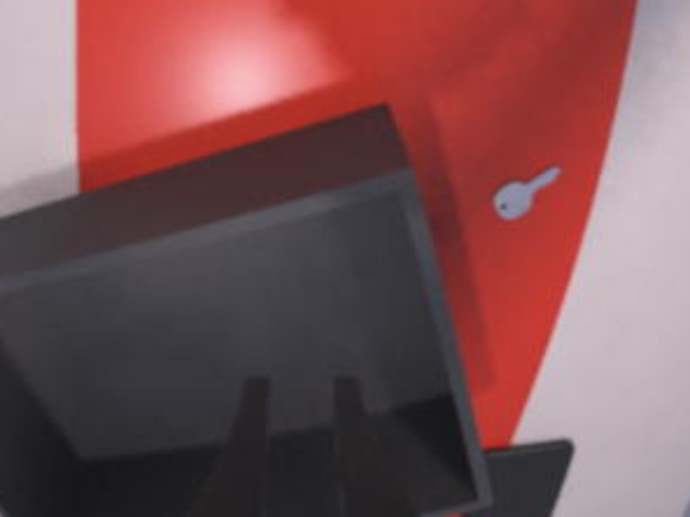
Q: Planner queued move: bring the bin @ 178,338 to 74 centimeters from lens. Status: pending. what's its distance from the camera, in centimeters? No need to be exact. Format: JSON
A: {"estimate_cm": 37}
